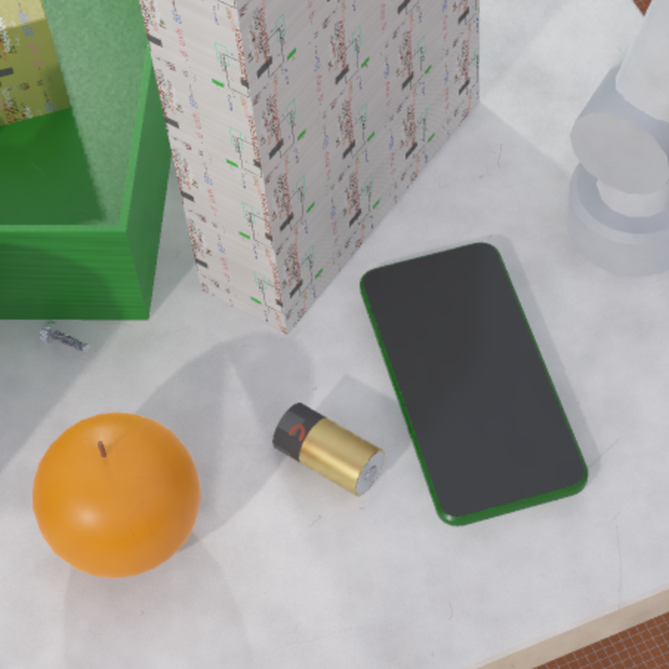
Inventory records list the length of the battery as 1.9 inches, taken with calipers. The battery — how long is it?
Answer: 1.9 inches end to end.
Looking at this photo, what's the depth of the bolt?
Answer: The camera is 32.7 inches from the bolt.
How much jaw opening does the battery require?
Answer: 0.9 inches wide.
